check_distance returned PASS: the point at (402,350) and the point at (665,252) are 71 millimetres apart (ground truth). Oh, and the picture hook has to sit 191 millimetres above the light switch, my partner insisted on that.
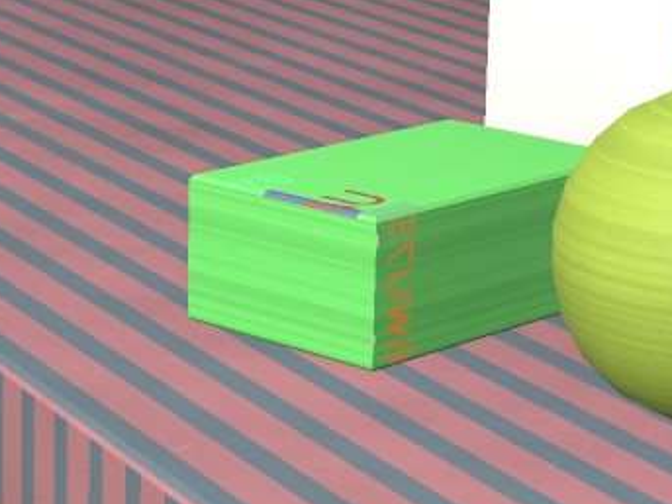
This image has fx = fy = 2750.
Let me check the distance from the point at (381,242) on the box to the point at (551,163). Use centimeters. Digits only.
5.6

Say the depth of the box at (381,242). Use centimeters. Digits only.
48.1

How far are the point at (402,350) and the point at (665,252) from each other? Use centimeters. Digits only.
7.1

